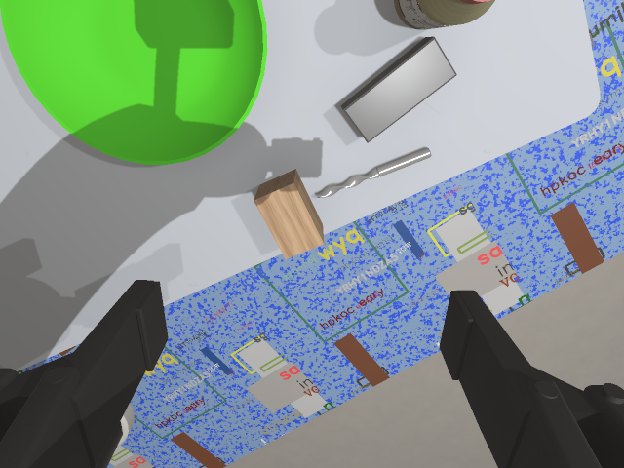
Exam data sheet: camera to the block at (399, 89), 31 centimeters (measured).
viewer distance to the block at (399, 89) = 31 centimeters
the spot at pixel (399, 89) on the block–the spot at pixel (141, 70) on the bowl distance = 20 centimeters
